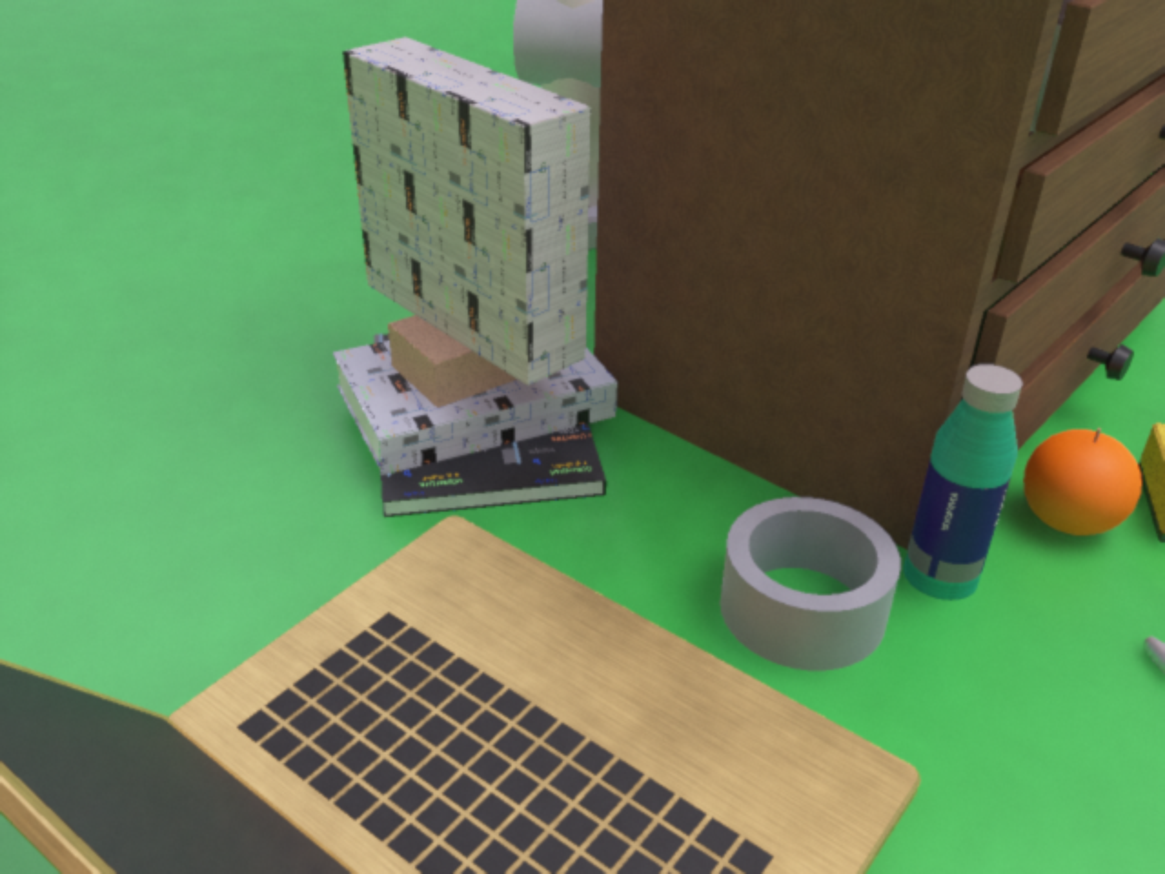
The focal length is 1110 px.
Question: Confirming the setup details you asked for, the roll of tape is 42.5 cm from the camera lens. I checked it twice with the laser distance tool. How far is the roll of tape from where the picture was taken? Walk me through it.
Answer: Distance from the camera ≈ 42.5 cm (given)
No estimate is needed, so the answer is 42.5 cm.
